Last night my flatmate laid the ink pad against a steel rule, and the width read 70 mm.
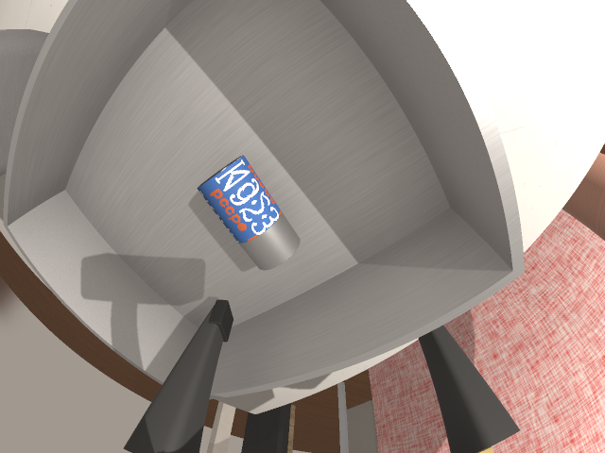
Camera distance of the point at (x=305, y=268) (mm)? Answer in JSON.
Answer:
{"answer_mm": 145}
